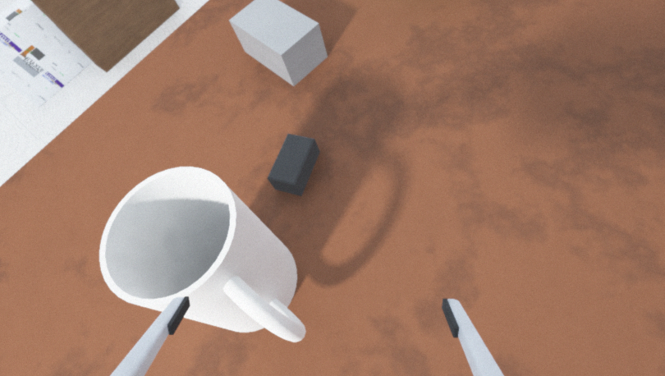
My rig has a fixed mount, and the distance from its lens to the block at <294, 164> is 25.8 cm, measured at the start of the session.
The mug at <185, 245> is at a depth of 22.3 cm.
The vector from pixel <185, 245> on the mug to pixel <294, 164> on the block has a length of 8.6 cm.
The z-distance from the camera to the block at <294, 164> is 25.8 cm.
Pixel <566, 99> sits 26.3 cm from the camera.
